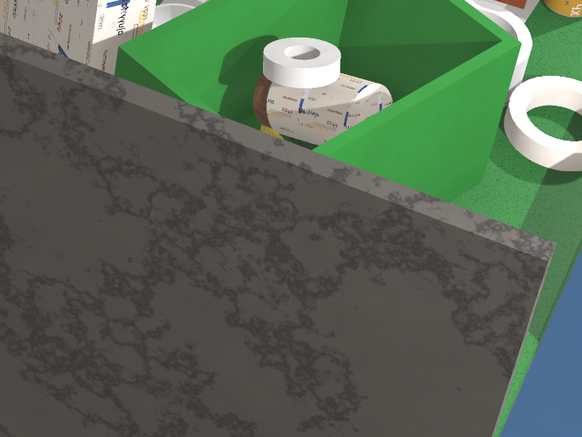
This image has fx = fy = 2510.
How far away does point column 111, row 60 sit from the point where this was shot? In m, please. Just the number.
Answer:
2.18
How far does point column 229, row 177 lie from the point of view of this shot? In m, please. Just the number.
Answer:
1.75
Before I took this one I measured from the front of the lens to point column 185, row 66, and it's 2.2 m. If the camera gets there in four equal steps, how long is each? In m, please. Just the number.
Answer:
0.55
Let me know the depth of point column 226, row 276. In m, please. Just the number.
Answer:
1.82
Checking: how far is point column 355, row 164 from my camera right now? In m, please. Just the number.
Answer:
2.12
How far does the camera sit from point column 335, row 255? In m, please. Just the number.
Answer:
1.77
